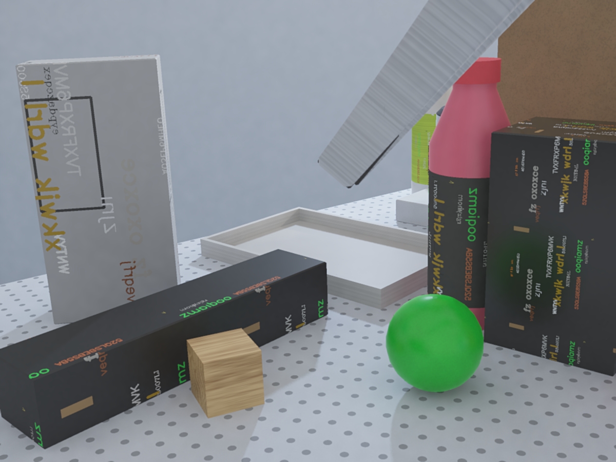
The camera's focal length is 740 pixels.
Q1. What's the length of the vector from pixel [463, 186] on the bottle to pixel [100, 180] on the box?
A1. Approx. 22.7 cm

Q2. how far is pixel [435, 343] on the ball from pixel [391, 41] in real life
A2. Approx. 253.8 cm

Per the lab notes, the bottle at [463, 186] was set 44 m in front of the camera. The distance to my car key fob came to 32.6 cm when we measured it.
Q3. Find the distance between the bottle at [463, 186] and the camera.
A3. About 43.8 cm, going by the photo. Is 44 m a typo?

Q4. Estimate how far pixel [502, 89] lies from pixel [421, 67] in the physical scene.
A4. Approx. 31.4 cm

